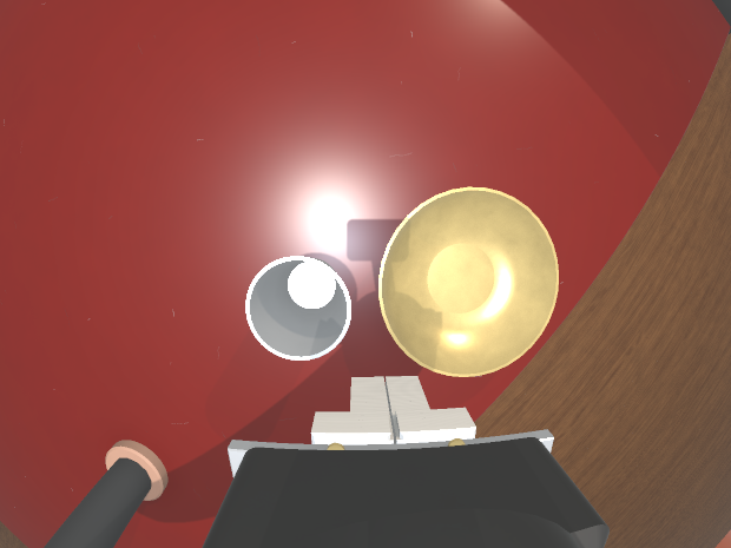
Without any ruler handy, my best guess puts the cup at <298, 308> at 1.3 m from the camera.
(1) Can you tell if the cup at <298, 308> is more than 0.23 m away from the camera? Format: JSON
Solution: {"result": true}
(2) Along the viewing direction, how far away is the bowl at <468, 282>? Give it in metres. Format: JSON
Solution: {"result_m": 0.38}
